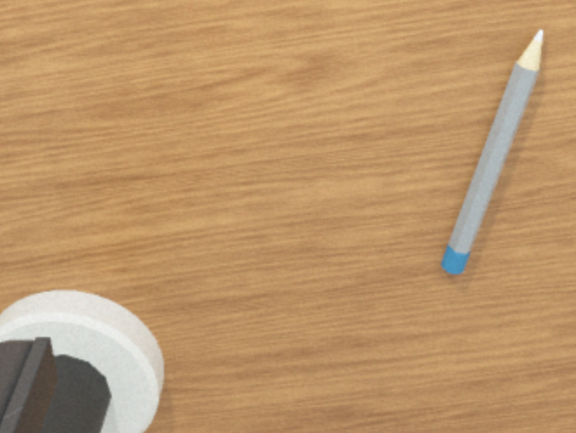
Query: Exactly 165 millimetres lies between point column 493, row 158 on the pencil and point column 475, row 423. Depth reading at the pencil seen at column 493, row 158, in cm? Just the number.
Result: 44.4
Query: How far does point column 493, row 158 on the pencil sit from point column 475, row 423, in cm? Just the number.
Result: 16.5
